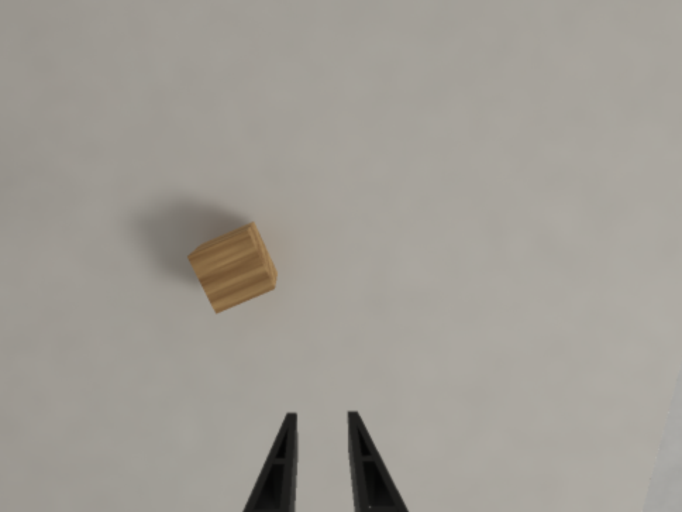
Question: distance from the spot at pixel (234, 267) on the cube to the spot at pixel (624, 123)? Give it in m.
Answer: 0.221 metres

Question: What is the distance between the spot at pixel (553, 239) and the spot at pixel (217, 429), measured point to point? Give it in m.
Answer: 0.224 metres

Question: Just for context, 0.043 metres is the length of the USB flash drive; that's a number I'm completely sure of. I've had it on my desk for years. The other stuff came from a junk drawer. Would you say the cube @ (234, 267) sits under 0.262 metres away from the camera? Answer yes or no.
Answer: yes

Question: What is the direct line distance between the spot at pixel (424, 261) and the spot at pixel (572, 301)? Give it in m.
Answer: 0.092 metres

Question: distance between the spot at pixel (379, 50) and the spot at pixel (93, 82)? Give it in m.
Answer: 0.145 metres

